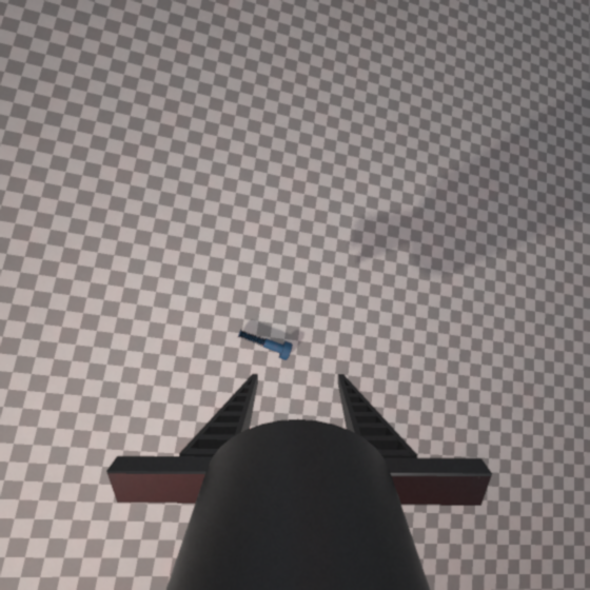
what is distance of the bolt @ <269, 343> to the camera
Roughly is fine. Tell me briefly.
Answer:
Roughly 21 cm.
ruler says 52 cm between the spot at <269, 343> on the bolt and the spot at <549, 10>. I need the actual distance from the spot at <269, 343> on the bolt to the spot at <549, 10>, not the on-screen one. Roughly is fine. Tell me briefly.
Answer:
52 cm
